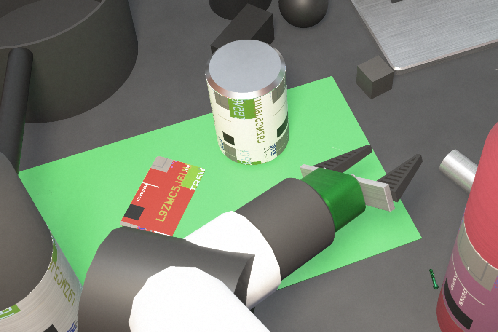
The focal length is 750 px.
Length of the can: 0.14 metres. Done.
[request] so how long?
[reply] 0.14 metres
